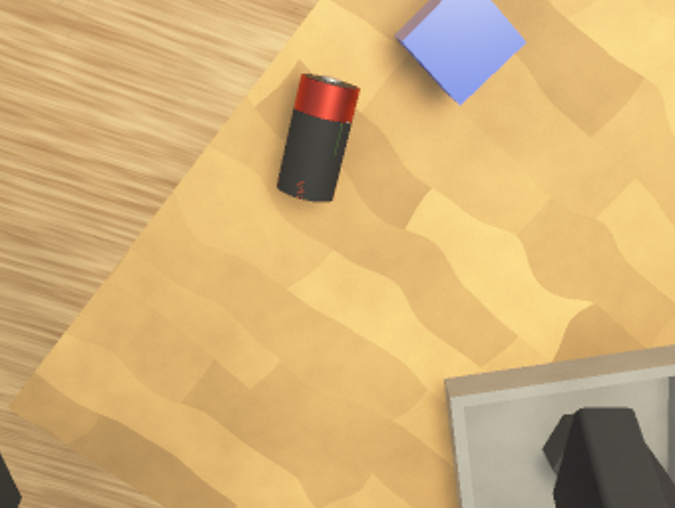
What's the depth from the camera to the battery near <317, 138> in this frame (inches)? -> 13.5 inches
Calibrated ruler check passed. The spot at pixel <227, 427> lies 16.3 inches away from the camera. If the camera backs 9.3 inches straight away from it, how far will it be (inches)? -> 25.6 inches
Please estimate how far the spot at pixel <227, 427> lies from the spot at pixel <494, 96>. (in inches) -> 8.2 inches
